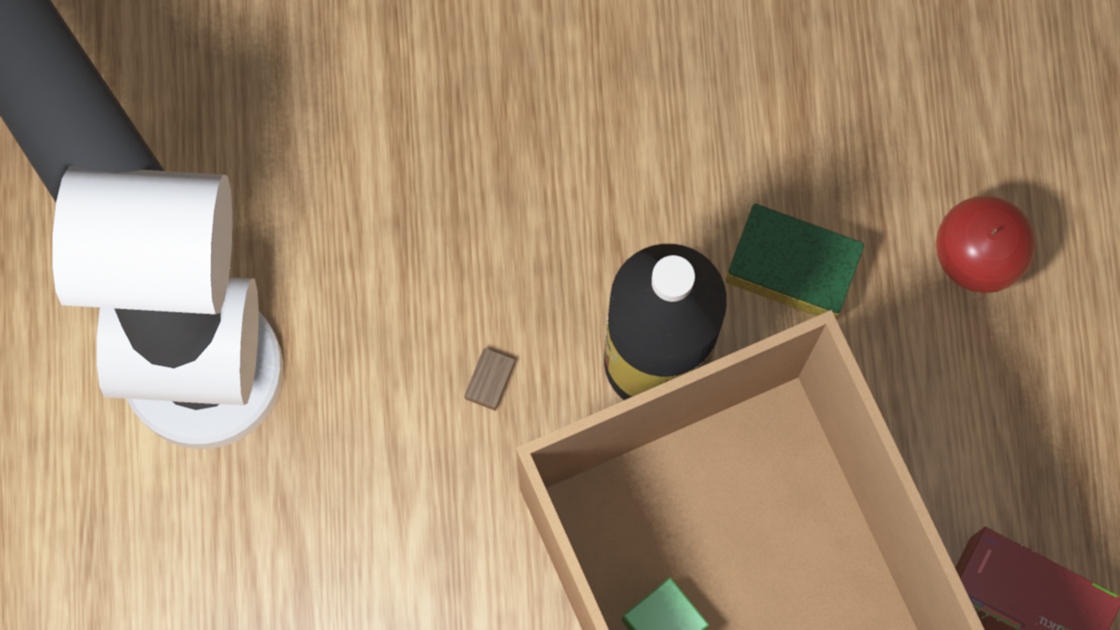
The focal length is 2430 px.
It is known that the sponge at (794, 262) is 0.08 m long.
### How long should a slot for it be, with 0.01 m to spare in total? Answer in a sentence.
Going by the figure you gave, it's 0.09 m.

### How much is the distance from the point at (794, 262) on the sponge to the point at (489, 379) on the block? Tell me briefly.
0.22 m

